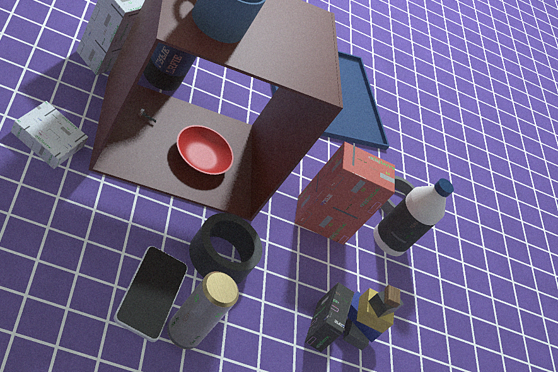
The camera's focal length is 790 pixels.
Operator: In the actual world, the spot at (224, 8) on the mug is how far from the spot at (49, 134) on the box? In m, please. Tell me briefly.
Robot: 0.358m or so.
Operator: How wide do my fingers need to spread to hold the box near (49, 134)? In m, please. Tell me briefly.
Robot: Looks like 0.096m.
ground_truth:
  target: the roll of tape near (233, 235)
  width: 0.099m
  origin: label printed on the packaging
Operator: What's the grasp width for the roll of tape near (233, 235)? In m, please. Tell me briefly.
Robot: Using the given value, 0.099m.
